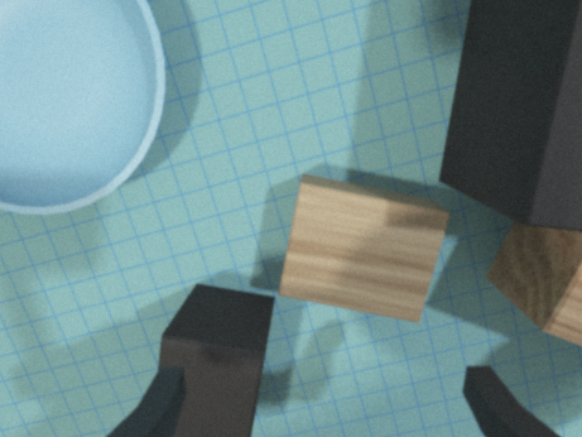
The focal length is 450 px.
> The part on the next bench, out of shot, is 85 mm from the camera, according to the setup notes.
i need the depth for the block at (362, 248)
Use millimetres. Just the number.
181
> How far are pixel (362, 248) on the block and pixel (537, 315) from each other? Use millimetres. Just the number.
68
